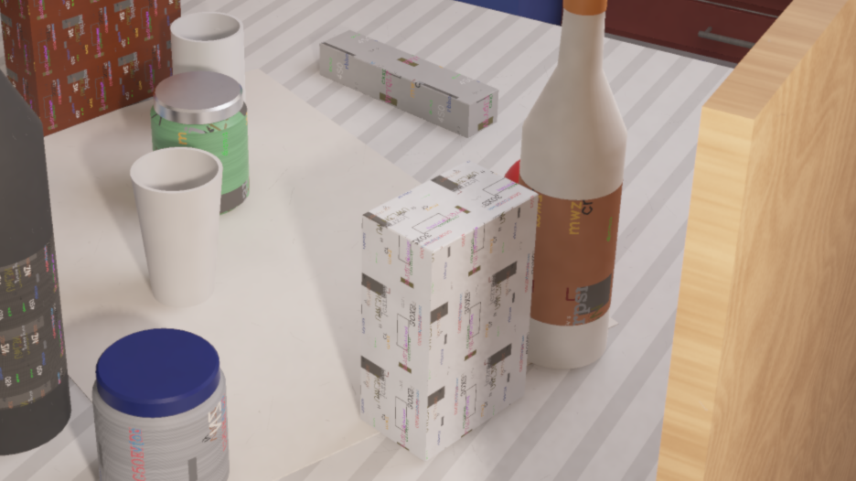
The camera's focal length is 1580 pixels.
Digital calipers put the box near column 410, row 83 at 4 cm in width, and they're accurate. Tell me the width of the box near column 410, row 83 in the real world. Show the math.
Actual span = 4.0 cm (from the question)
No estimate is needed, so the answer is 4.0 cm.
